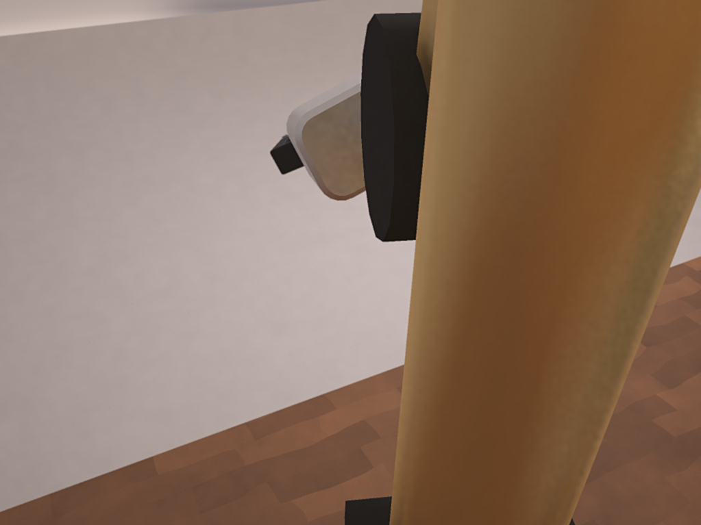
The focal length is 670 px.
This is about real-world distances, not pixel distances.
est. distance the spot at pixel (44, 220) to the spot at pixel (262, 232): 69 cm
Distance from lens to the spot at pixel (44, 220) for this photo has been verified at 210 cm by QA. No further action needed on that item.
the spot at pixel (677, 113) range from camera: 13 cm
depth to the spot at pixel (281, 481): 51 cm
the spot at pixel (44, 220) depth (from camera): 210 cm
